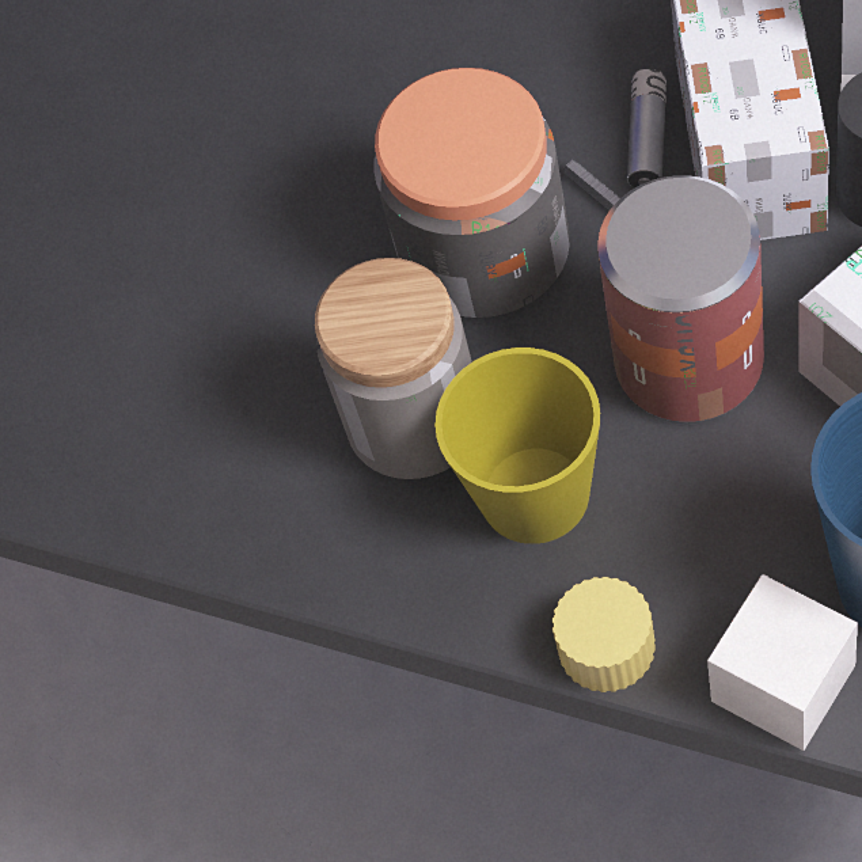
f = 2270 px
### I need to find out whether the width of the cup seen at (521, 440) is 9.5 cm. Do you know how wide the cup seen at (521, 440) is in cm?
7.4 cm

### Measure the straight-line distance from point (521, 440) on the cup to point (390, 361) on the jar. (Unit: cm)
10.4 cm

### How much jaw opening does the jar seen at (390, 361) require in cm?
6.6 cm

